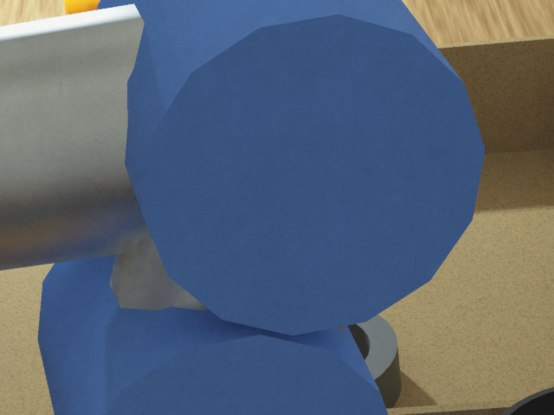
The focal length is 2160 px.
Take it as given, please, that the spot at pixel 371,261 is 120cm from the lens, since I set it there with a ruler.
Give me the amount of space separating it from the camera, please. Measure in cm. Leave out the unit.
120
